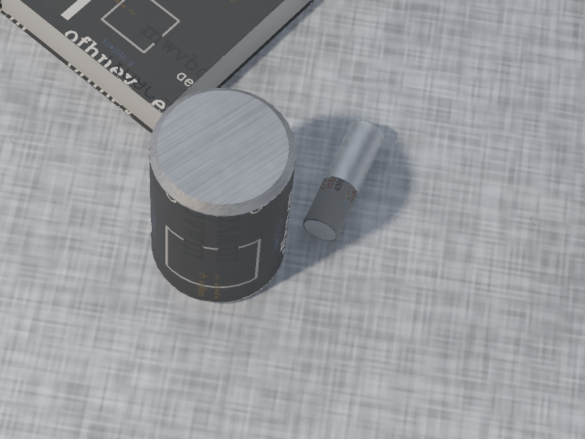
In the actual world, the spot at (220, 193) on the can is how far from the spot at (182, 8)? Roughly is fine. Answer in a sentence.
The direct distance between the spot at (220, 193) on the can and the spot at (182, 8) works out to 18 cm.
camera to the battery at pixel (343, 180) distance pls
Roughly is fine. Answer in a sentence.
In camera coordinates, the battery at pixel (343, 180) has a depth of 99 cm.
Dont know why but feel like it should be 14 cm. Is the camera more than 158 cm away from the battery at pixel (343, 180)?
no
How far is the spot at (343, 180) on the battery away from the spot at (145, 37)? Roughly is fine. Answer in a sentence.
Measured point to point, the spot at (343, 180) on the battery and the spot at (145, 37) are 14 cm apart.
